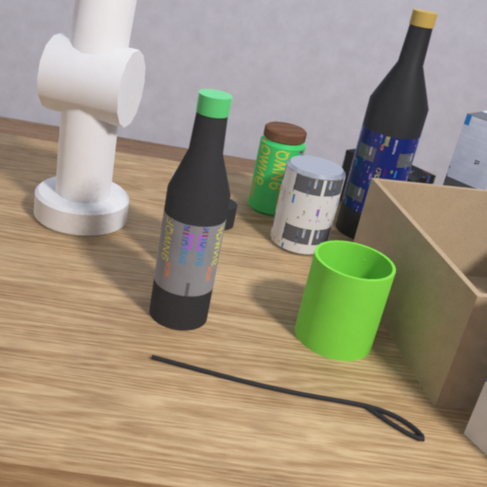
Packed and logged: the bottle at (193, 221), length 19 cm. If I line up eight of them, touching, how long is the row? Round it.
152 cm.
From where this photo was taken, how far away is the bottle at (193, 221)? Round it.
Around 51 cm.
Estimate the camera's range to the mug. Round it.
Around 53 cm.
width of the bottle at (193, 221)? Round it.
Around 5 cm.
